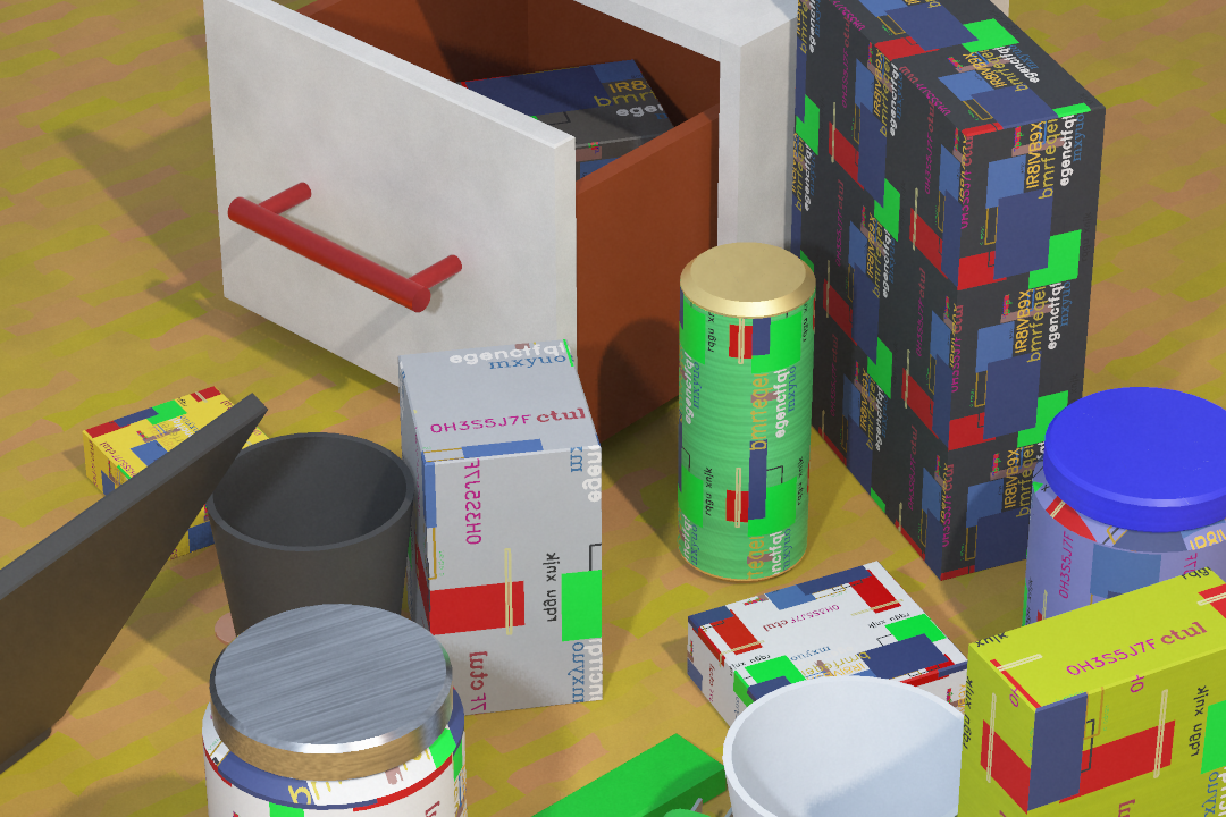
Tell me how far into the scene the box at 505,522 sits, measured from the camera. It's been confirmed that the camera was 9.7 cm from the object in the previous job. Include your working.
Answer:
True span ~ 14.0 cm
Endpoints: (497, 346), (511, 709)
Span in pixels = sqrt((511 - 497)**2 + (709 - 346)**2) = 363 px
Focal length ~ 3700 px
Distance = focal length * true span / span in pixels = 3700 * 14.0 / 363 = 142.7 cm
